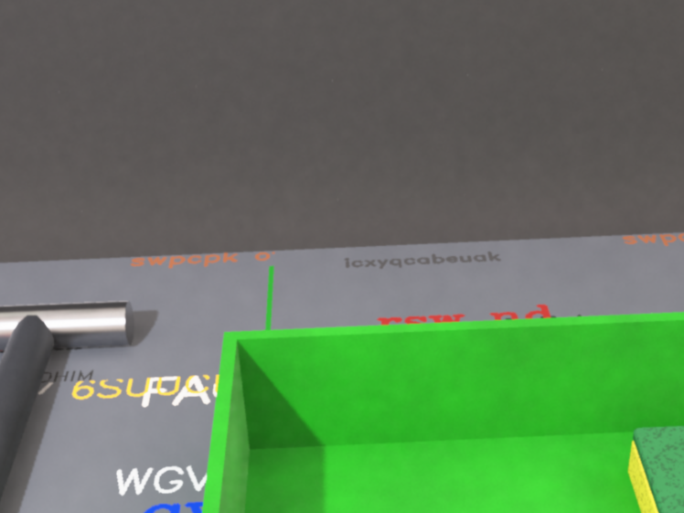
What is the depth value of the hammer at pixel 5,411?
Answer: I'd say 58.4 cm.
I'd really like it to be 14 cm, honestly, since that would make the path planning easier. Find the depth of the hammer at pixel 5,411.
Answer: Looks like 58.4 cm.
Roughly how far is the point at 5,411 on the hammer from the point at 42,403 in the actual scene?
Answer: That's roughly 4.3 cm.
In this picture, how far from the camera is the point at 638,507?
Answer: About 53.4 cm.
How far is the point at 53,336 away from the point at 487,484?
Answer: Around 27.3 cm.
